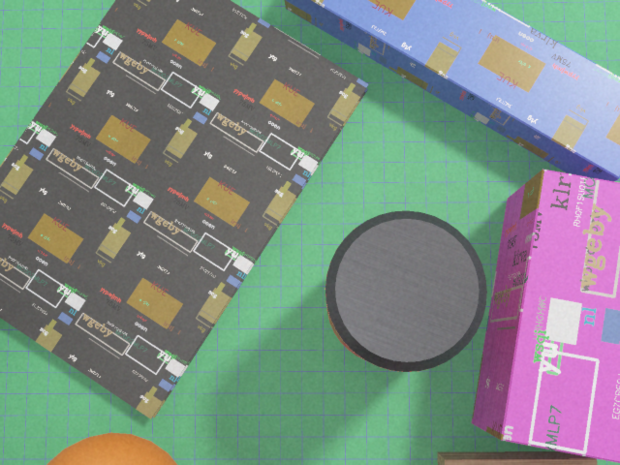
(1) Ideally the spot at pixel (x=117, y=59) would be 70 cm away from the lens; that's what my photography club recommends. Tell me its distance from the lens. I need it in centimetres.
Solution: 46.6 cm
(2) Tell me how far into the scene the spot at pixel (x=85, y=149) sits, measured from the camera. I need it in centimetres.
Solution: 46 cm
